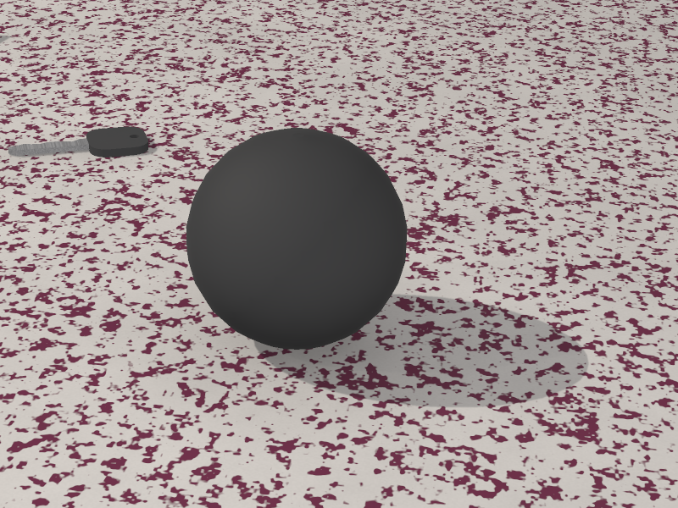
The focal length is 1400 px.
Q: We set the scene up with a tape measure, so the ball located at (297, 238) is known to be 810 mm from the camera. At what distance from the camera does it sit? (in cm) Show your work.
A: Distance from the camera ≈ 81.0 cm, as given
So the depth is 81.0 cm.
